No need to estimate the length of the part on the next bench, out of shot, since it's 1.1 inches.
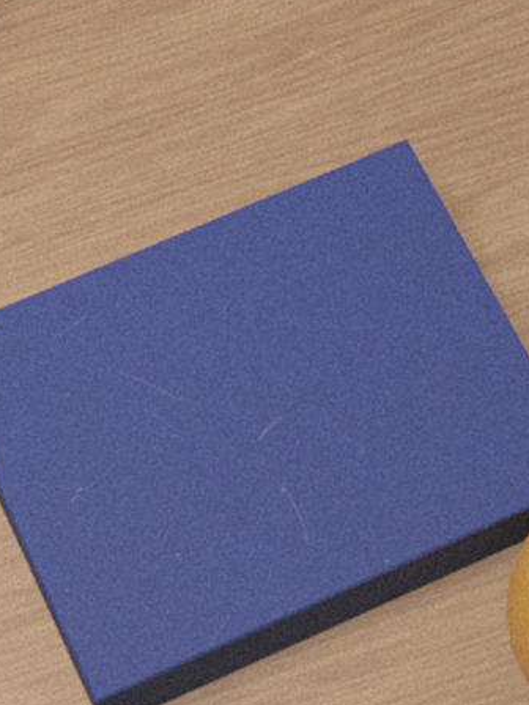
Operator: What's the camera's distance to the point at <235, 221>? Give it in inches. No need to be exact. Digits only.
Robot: 24
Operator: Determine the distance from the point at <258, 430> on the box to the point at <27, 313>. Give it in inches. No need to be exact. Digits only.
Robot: 3
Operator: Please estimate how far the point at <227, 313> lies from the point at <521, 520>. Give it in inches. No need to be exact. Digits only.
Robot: 4
